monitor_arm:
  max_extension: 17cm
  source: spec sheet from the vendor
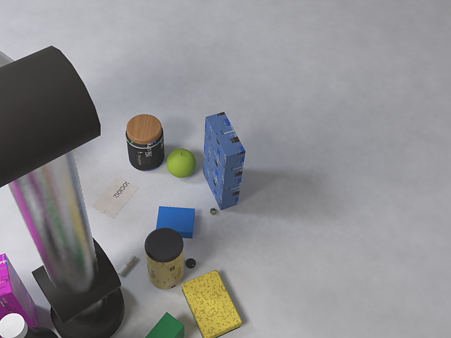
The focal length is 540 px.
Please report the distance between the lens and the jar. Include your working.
Real size: about 12.1 cm
Opposite edges: (143, 114), (146, 170)
Size in the image = sqrt((146 - 143)^2 + (170 - 114)^2) = 56 px
Depth = focal length * real size / size in the image = 540 * 12.1 / 56 = 116.7 cm
